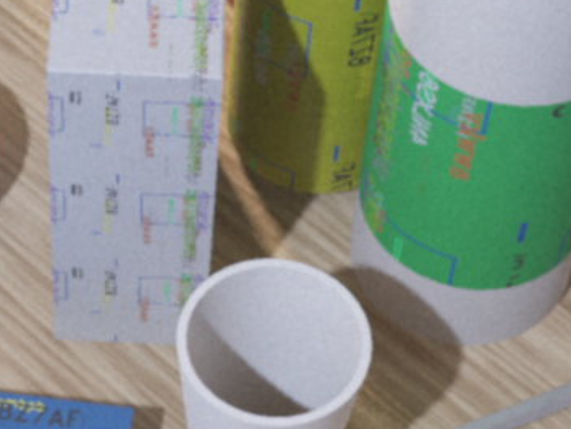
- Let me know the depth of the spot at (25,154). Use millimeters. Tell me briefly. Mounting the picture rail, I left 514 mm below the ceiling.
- Somewhere near 964 mm.
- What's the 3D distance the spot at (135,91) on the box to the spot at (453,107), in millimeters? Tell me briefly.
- About 110 mm apart.
